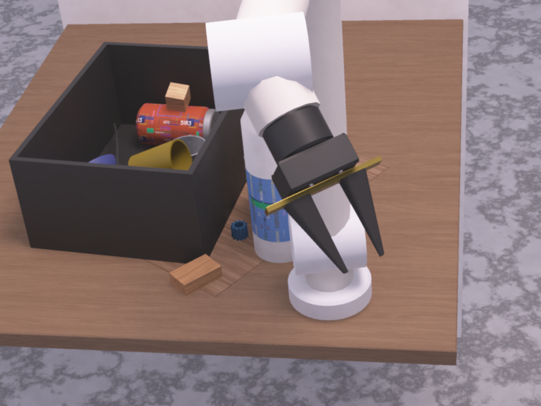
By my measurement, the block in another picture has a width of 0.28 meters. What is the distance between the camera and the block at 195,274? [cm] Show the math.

Physical size ~ 4.5 cm
Edges: (189, 262), (202, 287)
Apparent size = sqrt((202 - 189)**2 + (287 - 262)**2) = 28 px
Focal length ~ 1130 px
Depth = focal length * physical size / apparent size = 1130 * 4.5 / 28 = 181.6 cm
